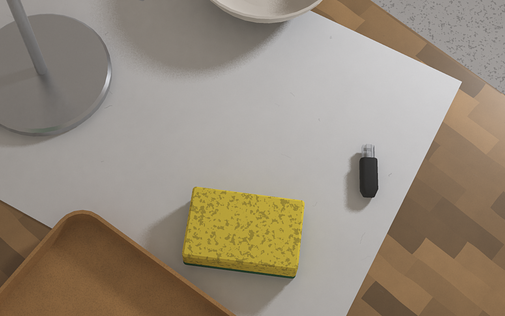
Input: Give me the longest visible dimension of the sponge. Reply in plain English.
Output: Looks like 0.104 meters.
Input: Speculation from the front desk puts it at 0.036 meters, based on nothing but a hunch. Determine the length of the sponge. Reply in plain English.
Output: About 0.104 meters, I think.
